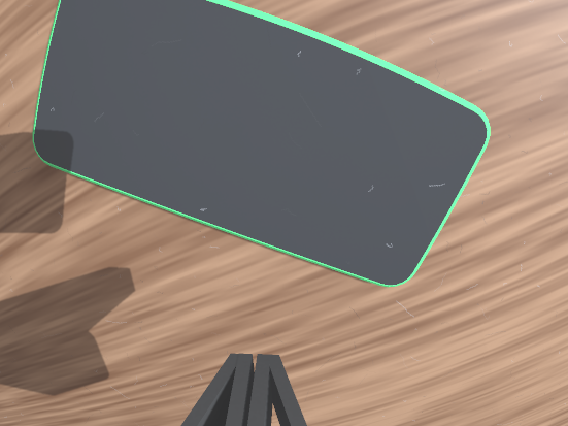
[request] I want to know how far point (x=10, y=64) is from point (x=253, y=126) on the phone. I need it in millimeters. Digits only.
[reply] 101
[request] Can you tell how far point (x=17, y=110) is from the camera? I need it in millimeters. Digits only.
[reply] 139
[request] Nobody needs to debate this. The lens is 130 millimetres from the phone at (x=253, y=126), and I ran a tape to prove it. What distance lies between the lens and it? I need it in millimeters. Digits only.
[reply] 130
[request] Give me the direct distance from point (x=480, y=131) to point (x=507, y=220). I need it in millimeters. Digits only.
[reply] 43
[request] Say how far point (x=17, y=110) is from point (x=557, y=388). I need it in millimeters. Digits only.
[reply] 298
